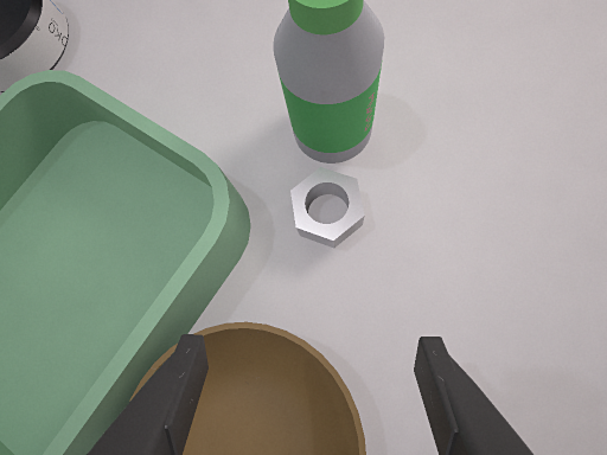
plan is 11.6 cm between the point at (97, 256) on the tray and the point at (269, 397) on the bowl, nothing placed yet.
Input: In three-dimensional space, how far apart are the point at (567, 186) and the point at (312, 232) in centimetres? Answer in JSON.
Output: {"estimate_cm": 15.3}
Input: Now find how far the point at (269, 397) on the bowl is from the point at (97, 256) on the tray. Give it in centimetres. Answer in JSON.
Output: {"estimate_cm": 13.7}
